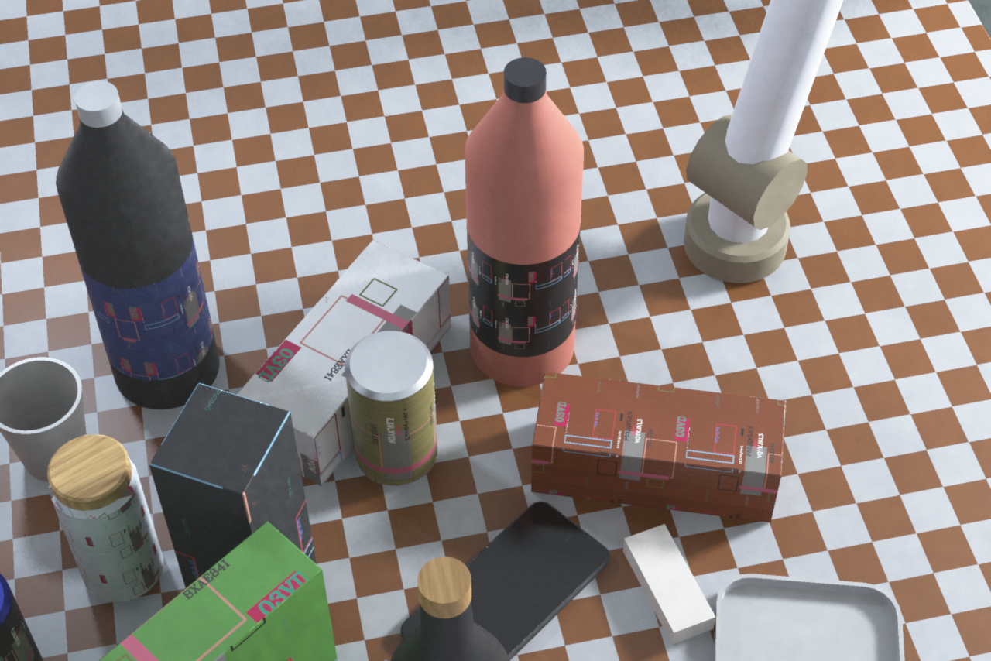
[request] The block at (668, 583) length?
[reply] 3.5 in
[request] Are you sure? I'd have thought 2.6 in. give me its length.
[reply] 3.5 in
